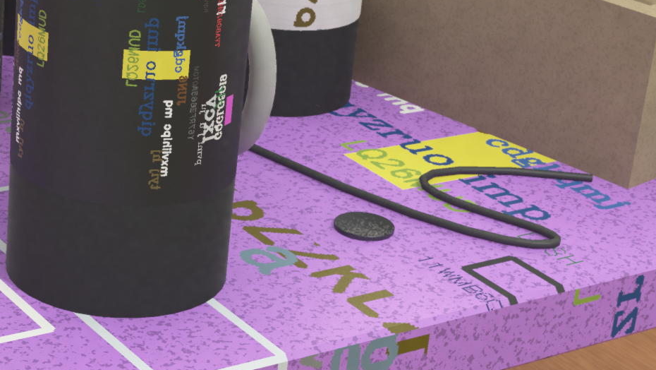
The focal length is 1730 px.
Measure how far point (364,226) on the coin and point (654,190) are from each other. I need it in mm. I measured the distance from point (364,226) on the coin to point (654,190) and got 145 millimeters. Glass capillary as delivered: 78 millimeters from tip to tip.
Taking depth into account, point (364,226) on the coin and point (654,190) are 145 millimeters apart.
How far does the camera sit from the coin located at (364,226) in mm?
Relative to the camera, the coin located at (364,226) sits at a depth of 657 millimeters.
